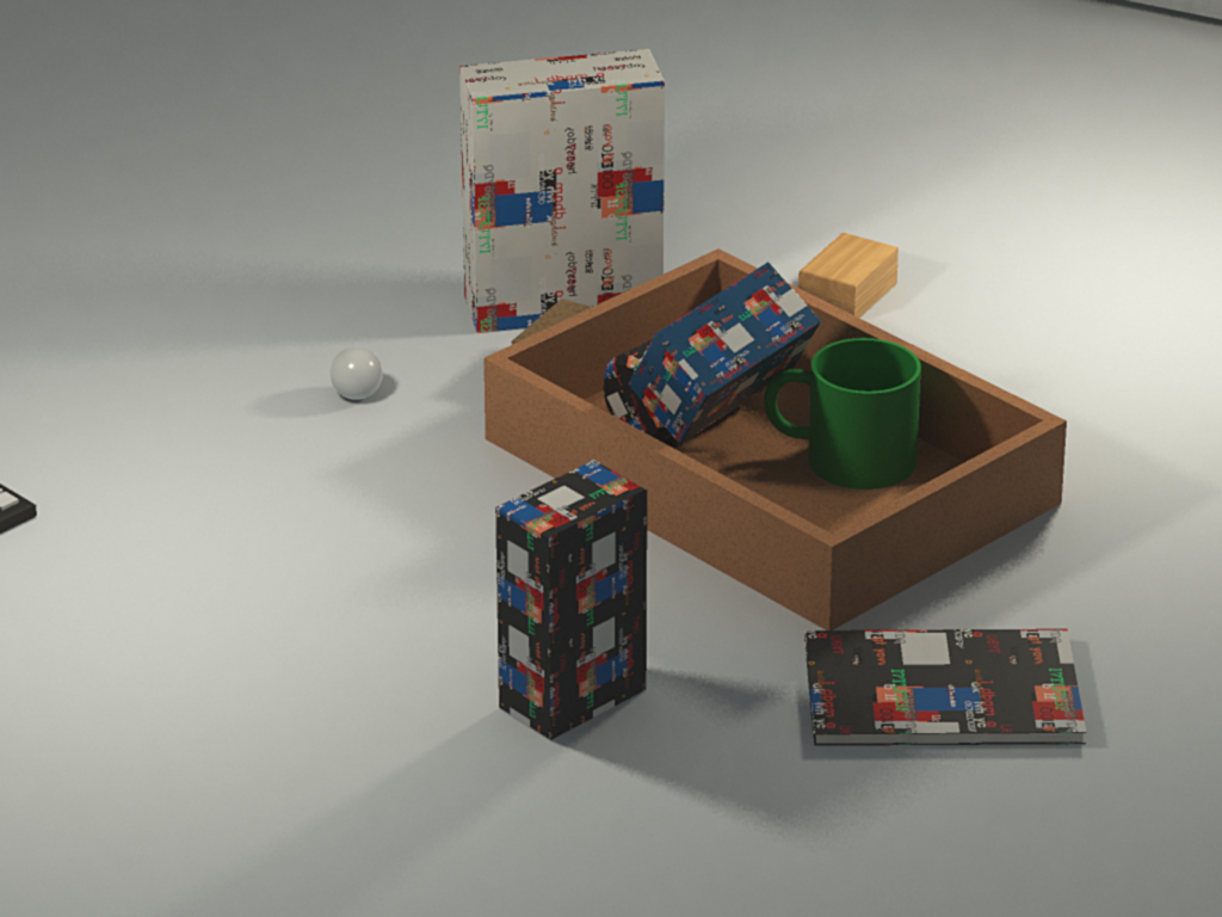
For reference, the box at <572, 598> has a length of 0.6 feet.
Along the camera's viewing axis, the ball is 11 feet out.
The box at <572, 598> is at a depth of 9.6 feet.
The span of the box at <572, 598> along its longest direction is 0.6 feet.
